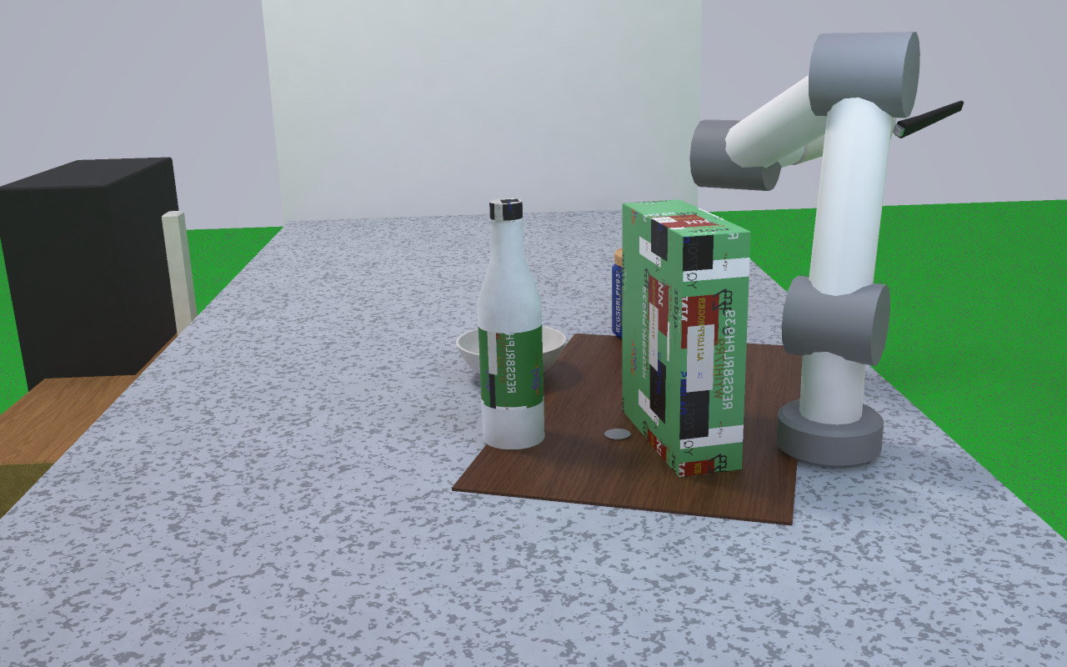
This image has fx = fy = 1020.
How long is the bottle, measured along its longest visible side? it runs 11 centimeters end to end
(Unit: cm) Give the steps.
True span ≈ 11.0 cm (your figure)
No estimate is needed, so the answer is 11.0 cm.
